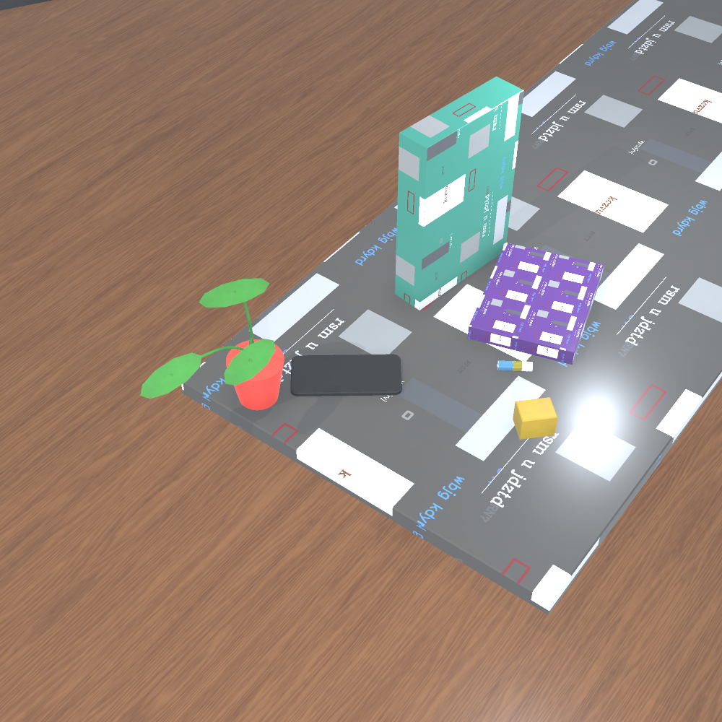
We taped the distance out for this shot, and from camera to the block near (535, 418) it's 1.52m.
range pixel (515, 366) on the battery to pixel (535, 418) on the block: 0.13m
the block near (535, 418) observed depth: 1.52m
